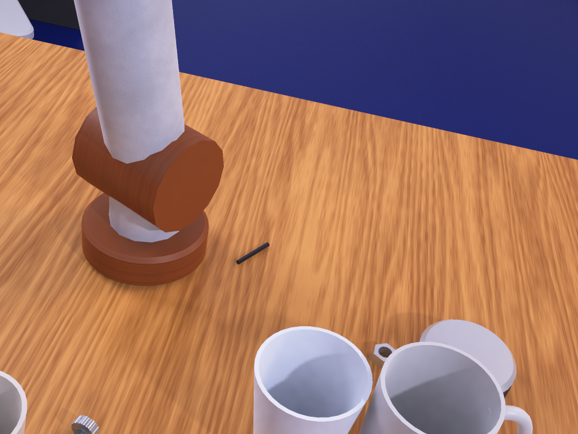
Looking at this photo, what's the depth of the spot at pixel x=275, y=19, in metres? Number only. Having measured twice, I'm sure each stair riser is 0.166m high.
3.266
